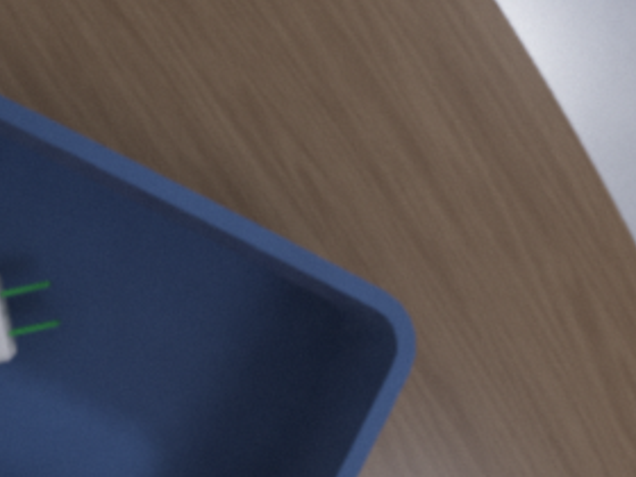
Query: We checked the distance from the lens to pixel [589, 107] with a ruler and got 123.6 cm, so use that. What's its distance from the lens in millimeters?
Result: The z-distance from the camera to pixel [589, 107] is 1236 mm.
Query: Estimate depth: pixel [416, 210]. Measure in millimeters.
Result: Pixel [416, 210] is at a depth of 382 mm.
